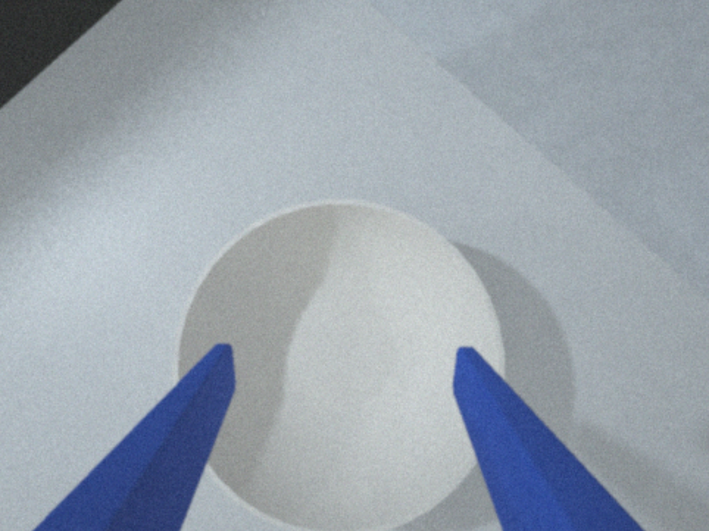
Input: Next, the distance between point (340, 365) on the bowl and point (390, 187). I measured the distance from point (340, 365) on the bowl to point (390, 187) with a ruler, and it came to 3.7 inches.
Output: 3.7 inches
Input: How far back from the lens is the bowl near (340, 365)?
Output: 7.5 inches
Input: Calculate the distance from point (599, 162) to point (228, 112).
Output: 36.9 inches
